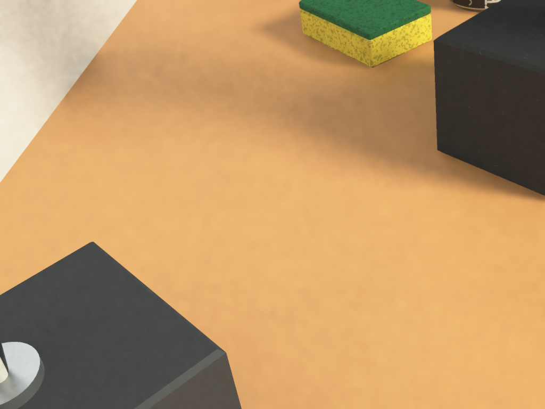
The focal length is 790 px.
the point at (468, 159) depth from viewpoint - 45.2 cm
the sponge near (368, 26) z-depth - 55.7 cm
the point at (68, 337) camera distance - 28.9 cm
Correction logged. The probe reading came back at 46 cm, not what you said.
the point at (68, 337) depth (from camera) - 46 cm
